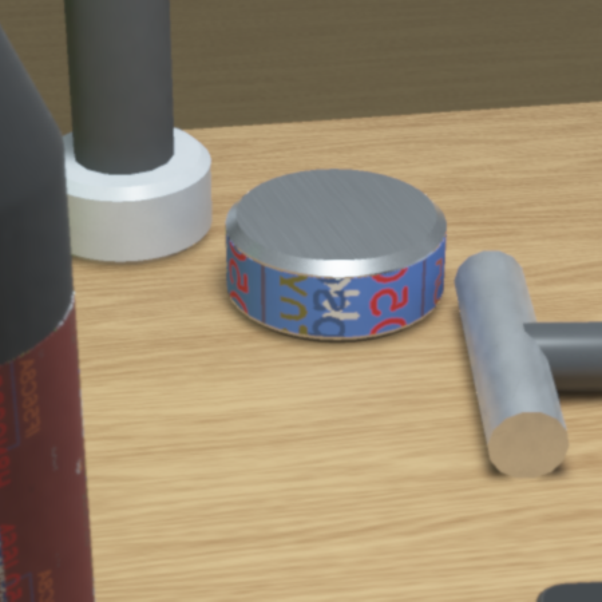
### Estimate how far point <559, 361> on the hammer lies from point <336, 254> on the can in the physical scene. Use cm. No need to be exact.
9

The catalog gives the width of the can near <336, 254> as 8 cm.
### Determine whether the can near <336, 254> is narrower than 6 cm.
no

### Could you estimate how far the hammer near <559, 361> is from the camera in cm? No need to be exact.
61

